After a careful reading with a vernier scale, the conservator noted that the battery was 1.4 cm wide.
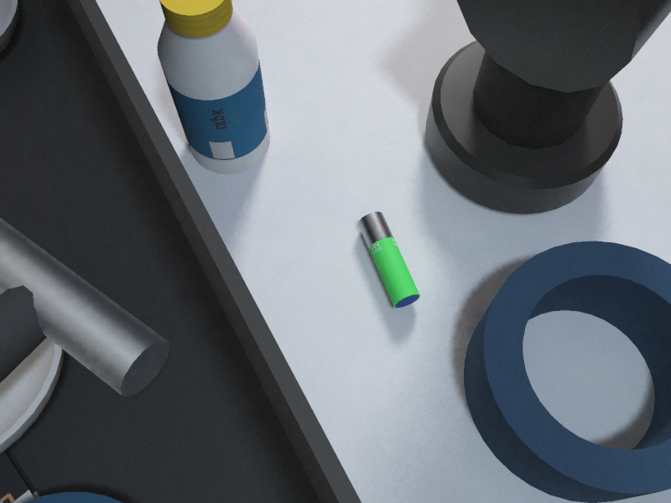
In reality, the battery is 1.4 cm wide.
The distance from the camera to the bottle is 31.7 cm.
